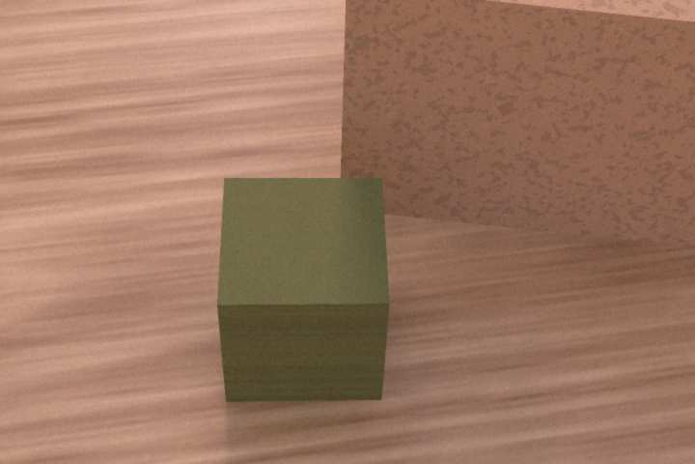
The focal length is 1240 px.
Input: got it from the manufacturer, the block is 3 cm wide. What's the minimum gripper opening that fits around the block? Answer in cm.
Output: 3 cm.
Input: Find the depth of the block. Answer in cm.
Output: Roughly 22 cm.
